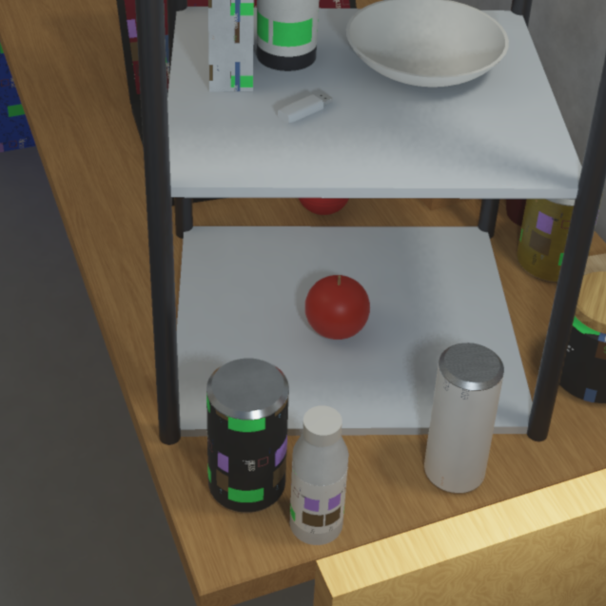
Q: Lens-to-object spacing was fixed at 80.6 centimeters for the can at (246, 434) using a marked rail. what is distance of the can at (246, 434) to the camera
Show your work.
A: Distance from the camera = 80.6 cm (given)
No estimate is needed, so the answer is 80.6 cm.
